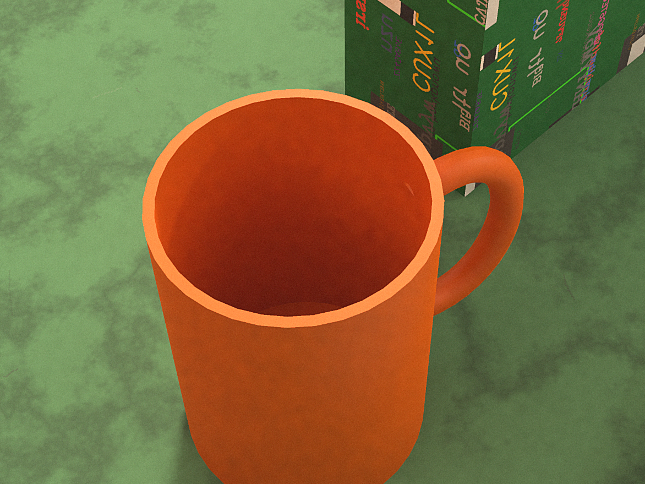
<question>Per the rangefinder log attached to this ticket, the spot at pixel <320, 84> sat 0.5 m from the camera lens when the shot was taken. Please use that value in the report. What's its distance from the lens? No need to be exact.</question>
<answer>0.5 m</answer>
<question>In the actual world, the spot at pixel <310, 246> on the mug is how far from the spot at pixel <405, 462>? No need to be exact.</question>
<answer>0.08 m</answer>
